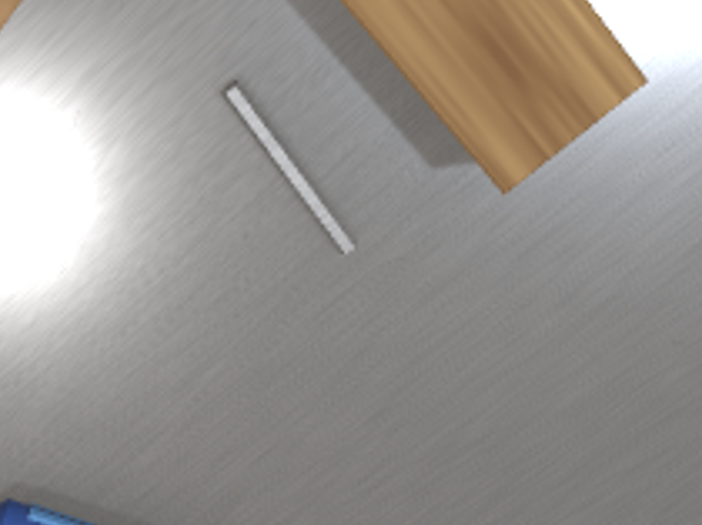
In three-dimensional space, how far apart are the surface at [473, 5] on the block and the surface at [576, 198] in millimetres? Roughly 76 mm.
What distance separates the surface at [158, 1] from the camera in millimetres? Roughly 299 mm.
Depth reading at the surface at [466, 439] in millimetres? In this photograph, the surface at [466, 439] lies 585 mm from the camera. 585 mm from the camera.
